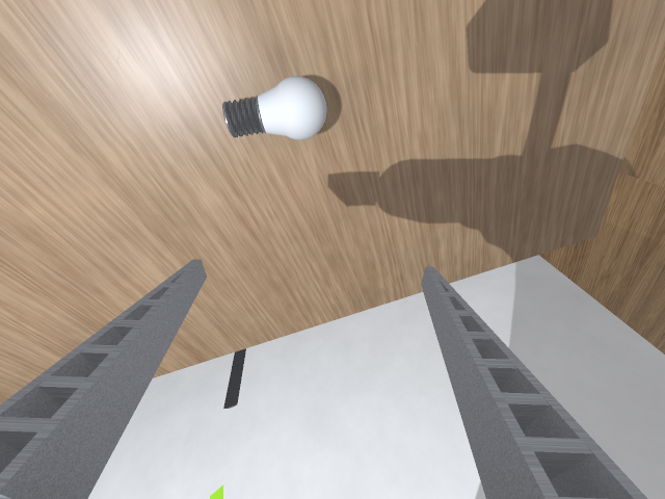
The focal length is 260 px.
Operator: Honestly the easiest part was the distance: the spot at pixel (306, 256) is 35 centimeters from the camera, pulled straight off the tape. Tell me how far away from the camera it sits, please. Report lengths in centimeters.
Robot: 35 centimetres
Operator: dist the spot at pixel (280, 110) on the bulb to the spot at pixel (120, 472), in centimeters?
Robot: 69.9 centimetres
